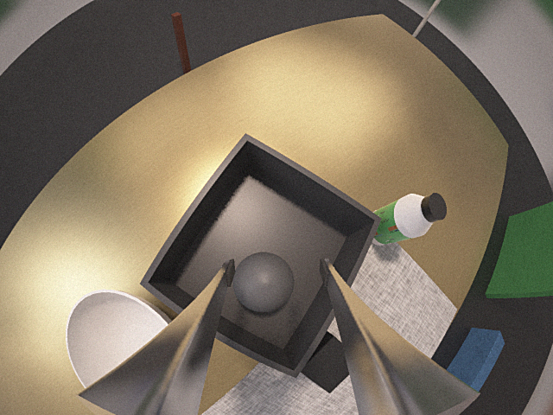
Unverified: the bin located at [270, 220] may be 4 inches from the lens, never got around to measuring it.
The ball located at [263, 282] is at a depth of 8 inches.
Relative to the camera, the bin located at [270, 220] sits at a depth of 11.4 inches.
